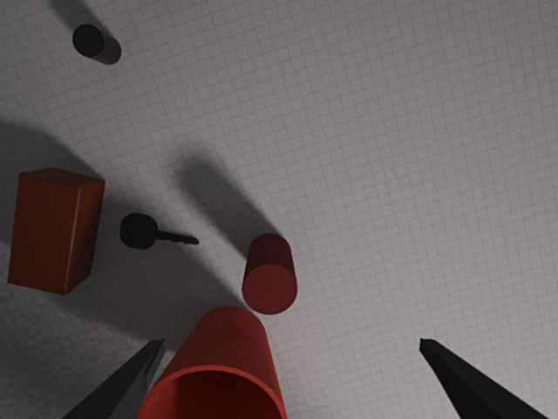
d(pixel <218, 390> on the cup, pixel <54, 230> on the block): 0.167 metres
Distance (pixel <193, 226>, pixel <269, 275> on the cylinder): 0.087 metres
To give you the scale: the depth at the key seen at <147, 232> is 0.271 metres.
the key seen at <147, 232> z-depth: 0.271 metres
